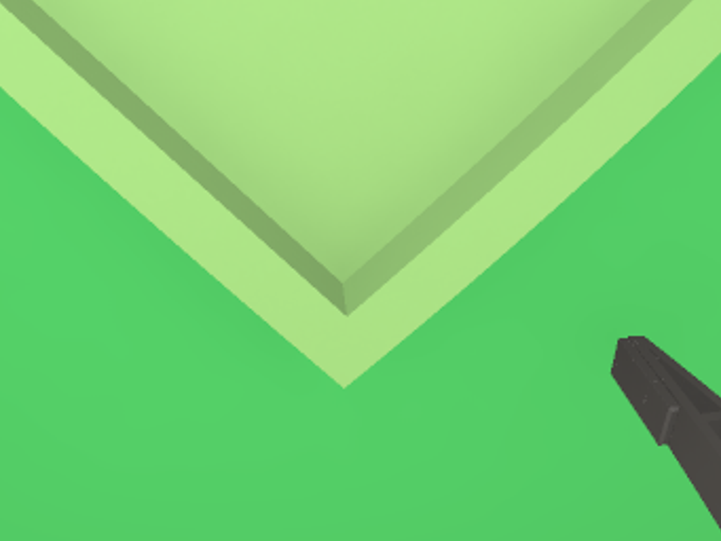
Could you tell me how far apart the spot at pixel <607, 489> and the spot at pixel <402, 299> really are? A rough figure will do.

6 centimeters

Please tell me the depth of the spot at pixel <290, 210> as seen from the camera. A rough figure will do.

11 centimeters

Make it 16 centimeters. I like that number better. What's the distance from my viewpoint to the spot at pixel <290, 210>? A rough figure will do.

11 centimeters

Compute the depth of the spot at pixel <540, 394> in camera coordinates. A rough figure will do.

13 centimeters

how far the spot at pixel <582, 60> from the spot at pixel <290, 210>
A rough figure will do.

4 centimeters

